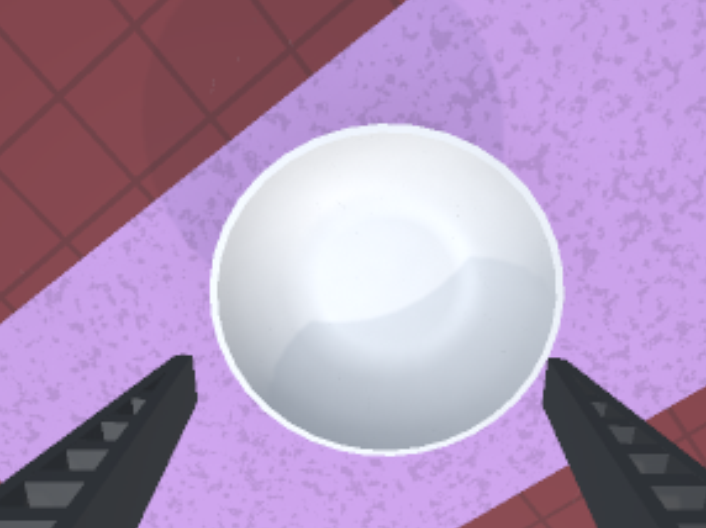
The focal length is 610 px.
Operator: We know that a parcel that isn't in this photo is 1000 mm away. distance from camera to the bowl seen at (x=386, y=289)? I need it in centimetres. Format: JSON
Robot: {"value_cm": 26.9}
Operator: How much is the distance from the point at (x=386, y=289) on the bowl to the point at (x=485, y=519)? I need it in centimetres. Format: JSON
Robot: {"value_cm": 14}
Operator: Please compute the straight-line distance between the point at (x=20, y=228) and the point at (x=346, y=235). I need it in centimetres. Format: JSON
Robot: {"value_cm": 14}
